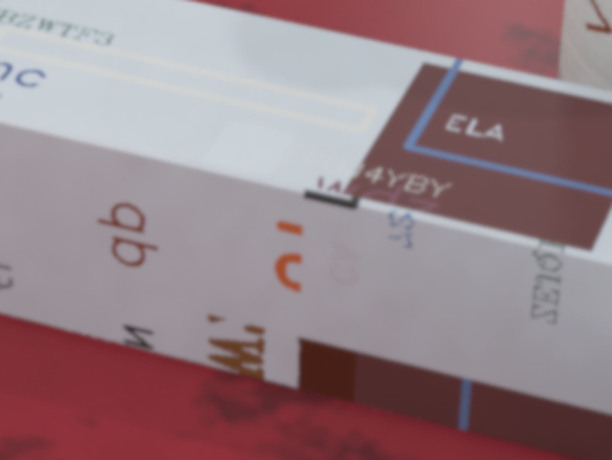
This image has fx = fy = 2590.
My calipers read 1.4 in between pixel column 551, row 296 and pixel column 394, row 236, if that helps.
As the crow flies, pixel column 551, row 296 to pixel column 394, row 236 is 1.4 in.
